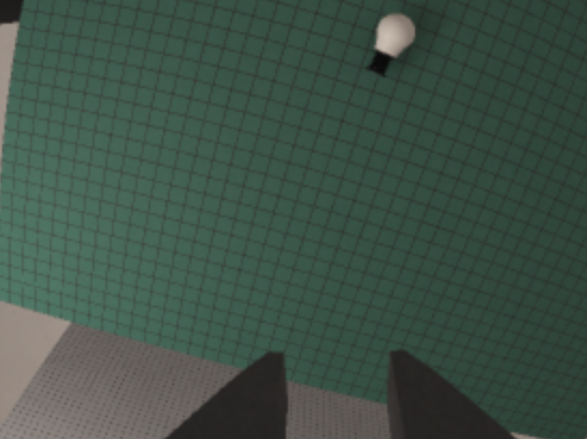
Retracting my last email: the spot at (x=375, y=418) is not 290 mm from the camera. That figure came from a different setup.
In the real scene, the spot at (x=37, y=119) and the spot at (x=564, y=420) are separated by 603 mm, point to point.
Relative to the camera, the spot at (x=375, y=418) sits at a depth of 781 mm.
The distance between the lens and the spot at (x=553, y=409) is 508 mm.
